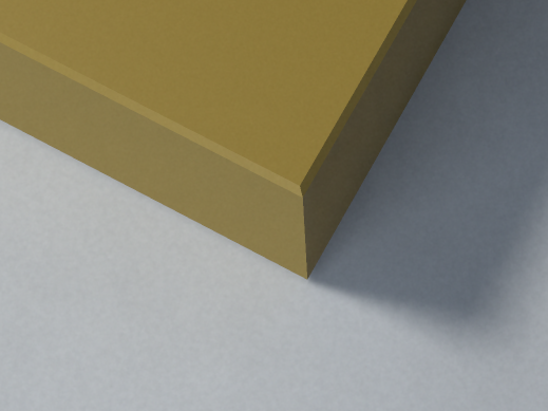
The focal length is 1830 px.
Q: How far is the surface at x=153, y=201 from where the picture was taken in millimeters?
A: 233 mm.
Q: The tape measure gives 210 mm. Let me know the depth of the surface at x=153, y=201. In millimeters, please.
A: 210 mm.
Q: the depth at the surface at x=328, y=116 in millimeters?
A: 181 mm.
